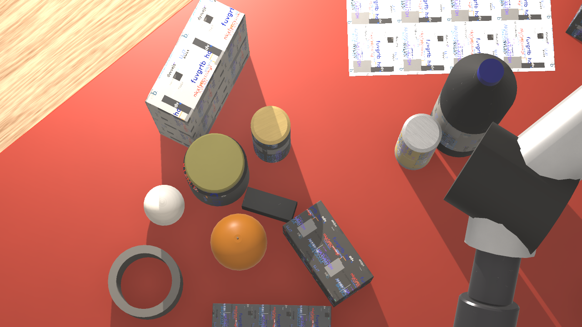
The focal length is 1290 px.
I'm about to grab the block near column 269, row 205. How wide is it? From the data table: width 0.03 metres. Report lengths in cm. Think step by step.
Real size = 3.0 cm (your figure)
So the width is 3.0 cm.
